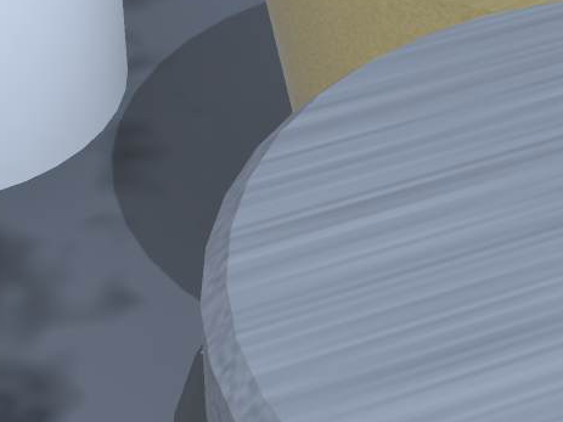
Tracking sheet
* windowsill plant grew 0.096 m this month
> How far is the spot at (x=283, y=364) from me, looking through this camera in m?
0.15
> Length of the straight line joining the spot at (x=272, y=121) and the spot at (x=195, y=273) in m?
0.039
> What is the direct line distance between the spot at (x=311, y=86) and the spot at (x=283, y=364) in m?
0.117
